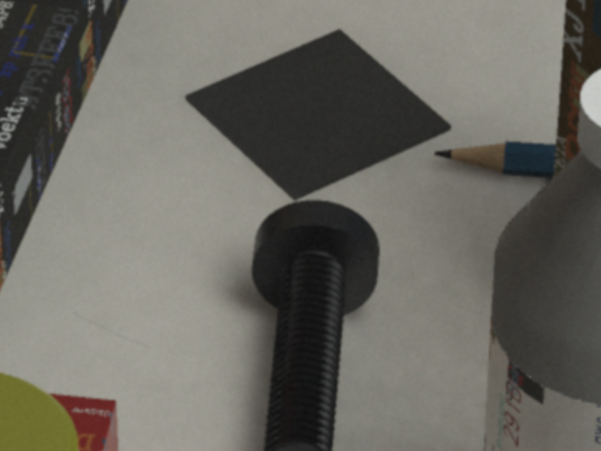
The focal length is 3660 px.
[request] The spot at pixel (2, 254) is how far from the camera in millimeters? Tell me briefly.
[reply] Somewhere near 1113mm.
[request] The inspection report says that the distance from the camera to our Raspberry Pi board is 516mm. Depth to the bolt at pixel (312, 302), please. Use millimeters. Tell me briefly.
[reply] About 1074mm from the camera.
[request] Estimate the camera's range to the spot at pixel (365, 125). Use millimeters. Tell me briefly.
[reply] About 1176mm.
